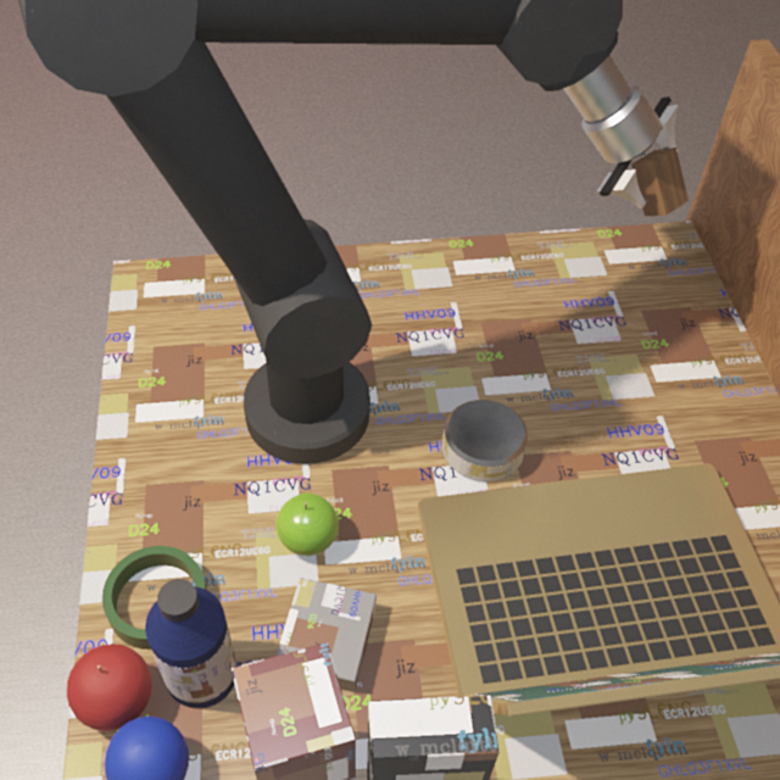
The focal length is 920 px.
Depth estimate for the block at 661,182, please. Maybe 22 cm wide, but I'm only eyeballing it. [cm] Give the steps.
Actual size ≈ 4.4 cm
Endpoints: (639, 187), (683, 177)
Size in the image = √((683 - 639)² + (187 - 177)²) = 45 px
Distance = focal length × actual size / size in the image = 920 × 4.4 / 45 = 90.0 cm
